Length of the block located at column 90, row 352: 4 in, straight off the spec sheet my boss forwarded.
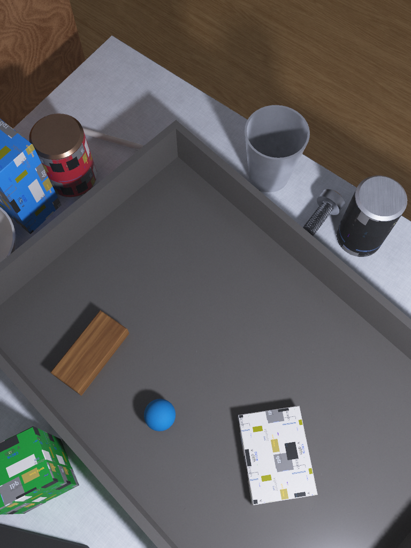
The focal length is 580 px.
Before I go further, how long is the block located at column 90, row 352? Using the given value, 4 in.
